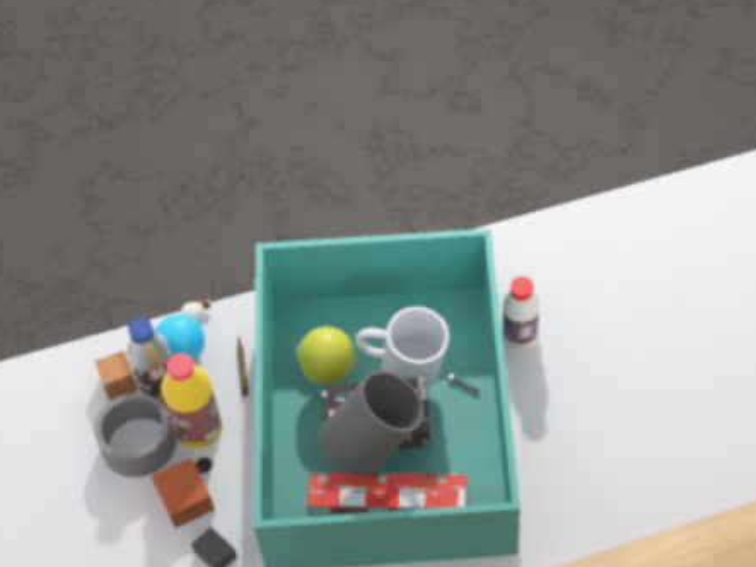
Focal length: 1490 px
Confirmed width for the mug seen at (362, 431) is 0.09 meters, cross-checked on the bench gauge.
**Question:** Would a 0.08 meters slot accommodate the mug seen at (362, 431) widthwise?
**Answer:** No.

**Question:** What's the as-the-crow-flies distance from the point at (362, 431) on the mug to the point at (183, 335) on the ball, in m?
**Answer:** Around 0.39 meters.

